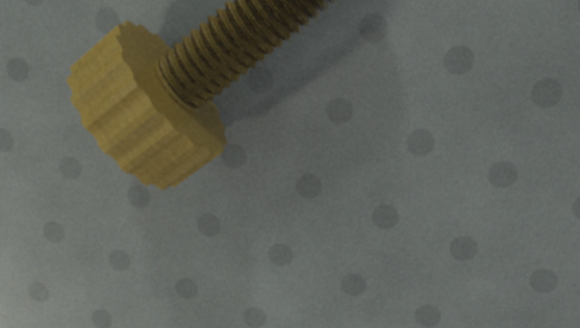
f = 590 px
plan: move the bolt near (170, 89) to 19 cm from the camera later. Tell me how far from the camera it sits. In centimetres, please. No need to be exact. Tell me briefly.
Depth: 17 cm.
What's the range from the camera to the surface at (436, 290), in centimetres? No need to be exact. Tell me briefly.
Close to 21 cm.
